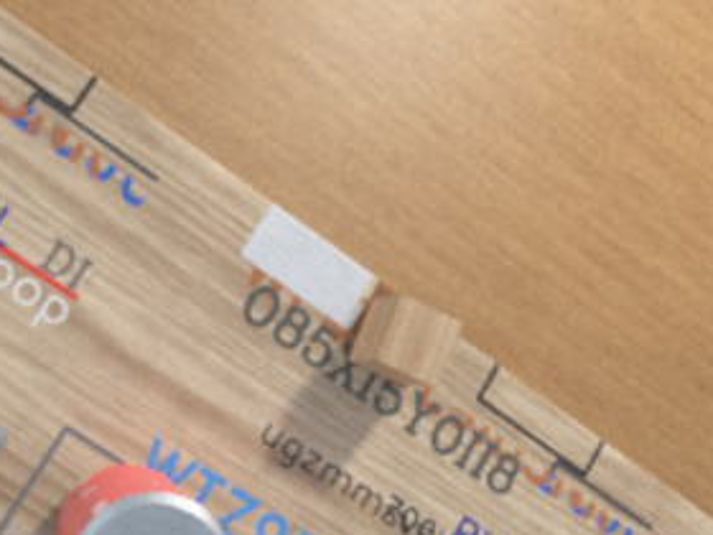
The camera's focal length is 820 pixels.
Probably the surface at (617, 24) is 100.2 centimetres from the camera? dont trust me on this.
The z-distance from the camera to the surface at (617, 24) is 173.1 centimetres.
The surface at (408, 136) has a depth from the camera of 153.6 centimetres.
